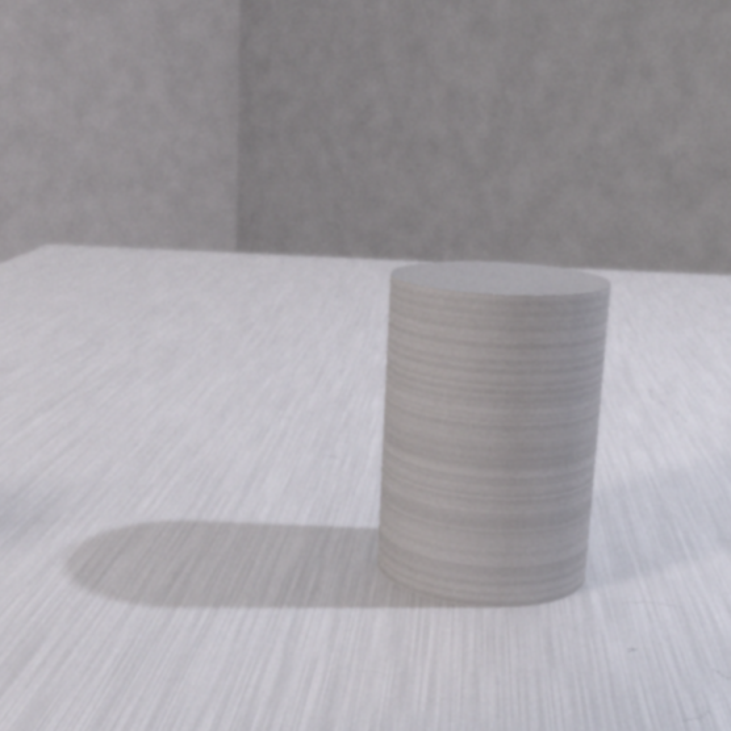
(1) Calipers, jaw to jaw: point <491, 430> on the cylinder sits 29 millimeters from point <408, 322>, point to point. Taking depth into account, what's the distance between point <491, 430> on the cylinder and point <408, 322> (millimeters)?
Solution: 29 millimeters
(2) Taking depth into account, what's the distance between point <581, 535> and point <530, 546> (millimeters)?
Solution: 16 millimeters
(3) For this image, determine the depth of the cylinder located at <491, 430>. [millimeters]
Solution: 278 millimeters
